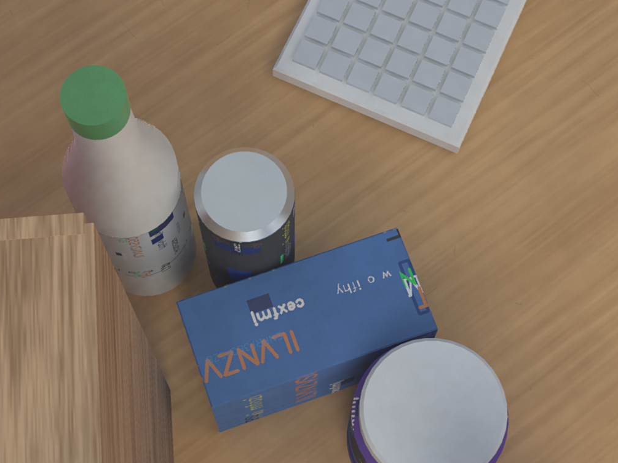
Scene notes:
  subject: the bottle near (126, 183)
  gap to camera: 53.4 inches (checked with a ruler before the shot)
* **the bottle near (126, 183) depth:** 53.4 inches.
